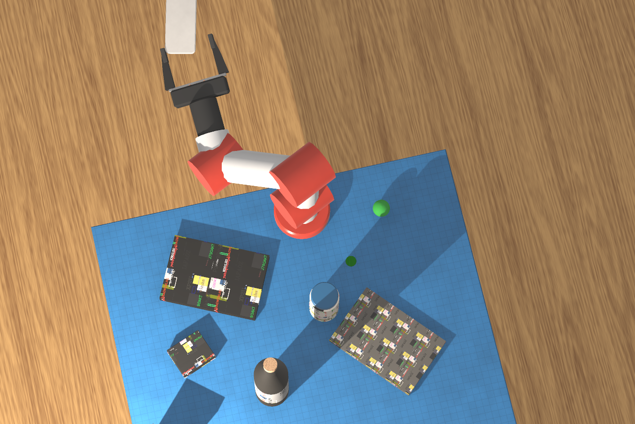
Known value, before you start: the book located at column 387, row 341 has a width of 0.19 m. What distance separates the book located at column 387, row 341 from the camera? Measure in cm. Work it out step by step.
Actual size ≈ 19.0 cm (given)
Endpoints: (368, 368), (406, 313)
Size in the image = √((406 − 368)² + (368 − 313)²) = 67 px
Focal length ≈ 2070 px
Distance from the camera = focal length × actual size / size in the image = 2070 × 19.0 / 67 = 587.0 cm
